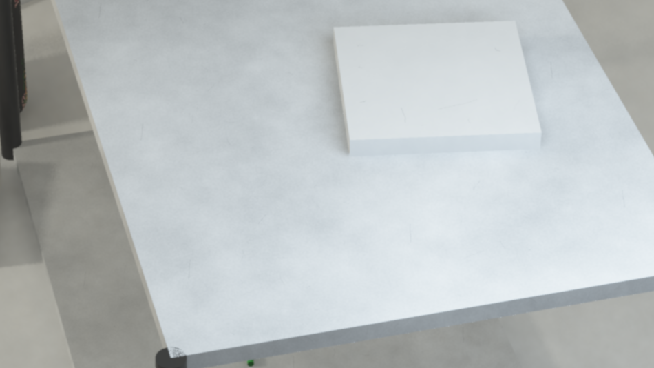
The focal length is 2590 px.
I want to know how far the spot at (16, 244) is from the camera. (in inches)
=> 59.9
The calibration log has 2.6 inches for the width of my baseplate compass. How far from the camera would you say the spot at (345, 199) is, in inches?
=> 45
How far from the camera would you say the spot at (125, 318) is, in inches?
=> 57.5
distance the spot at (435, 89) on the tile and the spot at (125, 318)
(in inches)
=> 13.2
